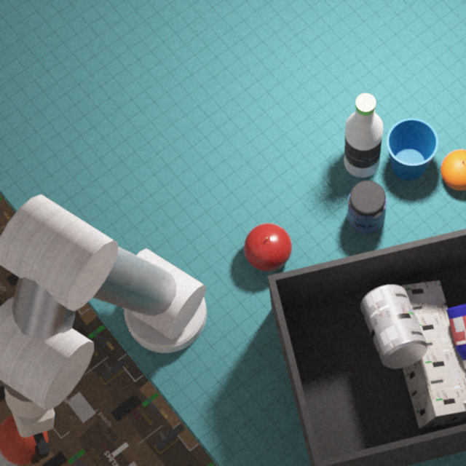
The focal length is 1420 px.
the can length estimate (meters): 0.13
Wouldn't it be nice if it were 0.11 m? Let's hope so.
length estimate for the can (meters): 0.13
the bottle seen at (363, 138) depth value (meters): 2.23
